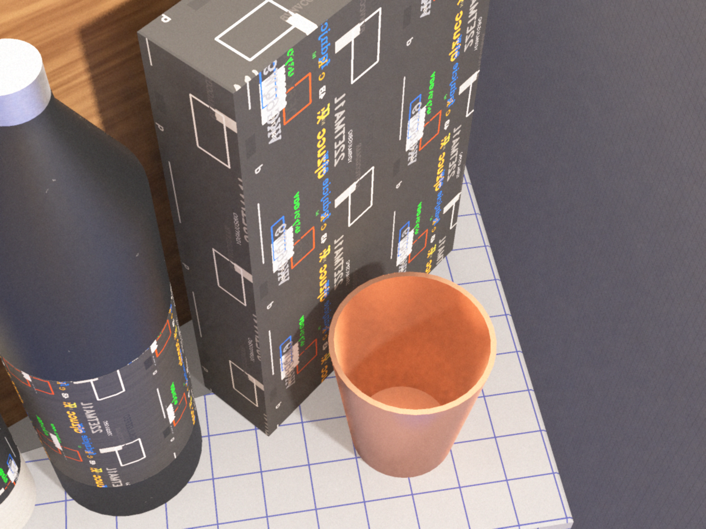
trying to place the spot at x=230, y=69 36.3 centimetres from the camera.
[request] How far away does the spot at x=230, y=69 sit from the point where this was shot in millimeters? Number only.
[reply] 430
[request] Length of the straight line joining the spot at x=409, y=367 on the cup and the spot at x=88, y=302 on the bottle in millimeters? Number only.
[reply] 255
